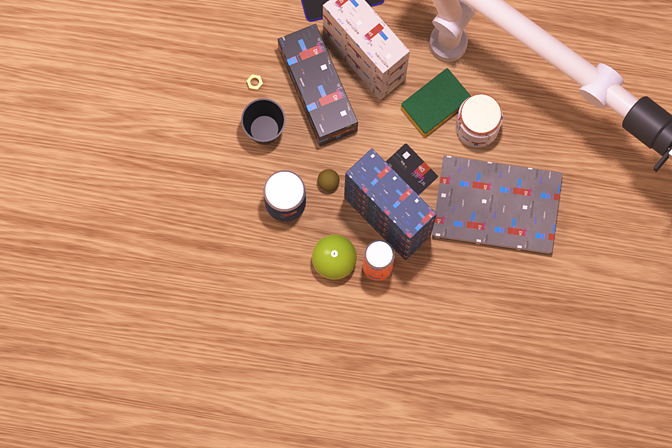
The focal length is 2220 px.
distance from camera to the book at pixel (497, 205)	3.96 meters.
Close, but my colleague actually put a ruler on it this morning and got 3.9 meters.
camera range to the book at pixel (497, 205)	3.9 meters.
